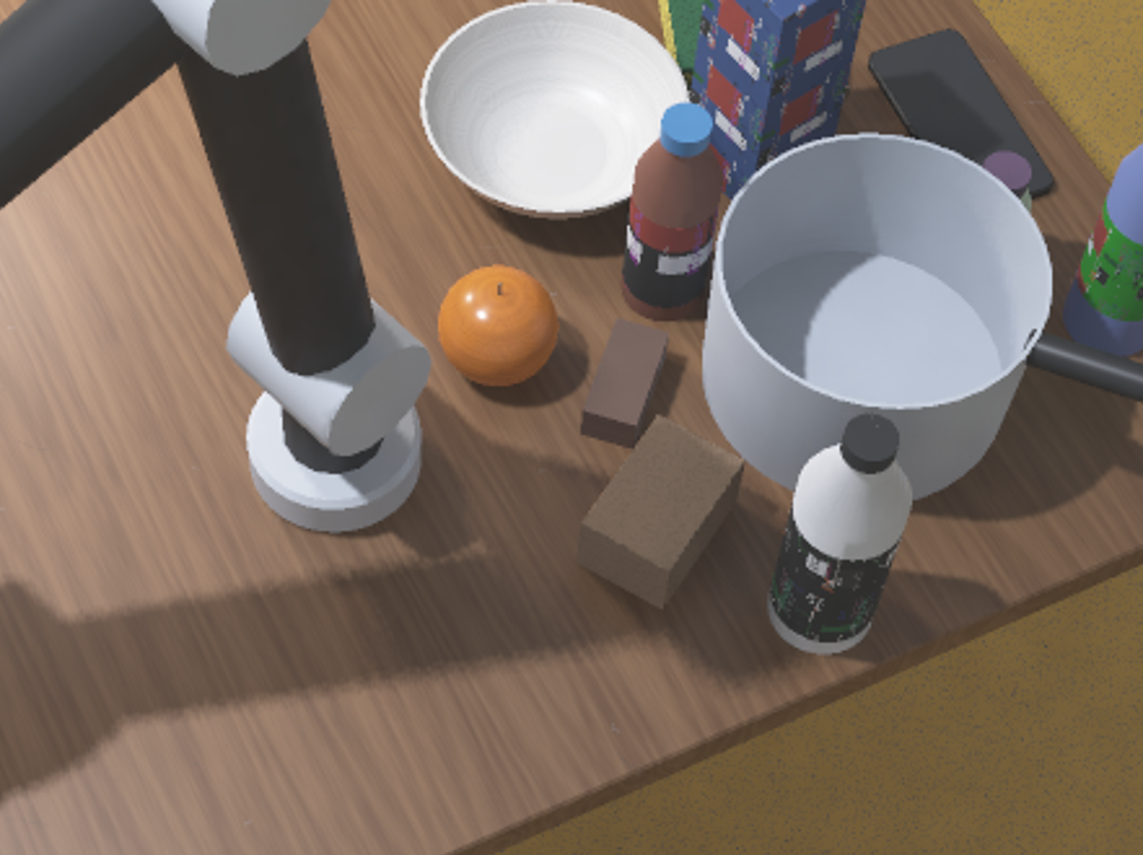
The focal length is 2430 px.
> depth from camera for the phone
1.64 m
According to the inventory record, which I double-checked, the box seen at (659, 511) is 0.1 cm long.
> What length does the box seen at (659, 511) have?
About 0.1 m, going by the photo. Is 0.1 cm a typo?
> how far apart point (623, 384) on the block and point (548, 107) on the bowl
0.24 m
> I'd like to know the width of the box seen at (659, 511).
0.07 m
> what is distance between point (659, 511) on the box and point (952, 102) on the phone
0.41 m
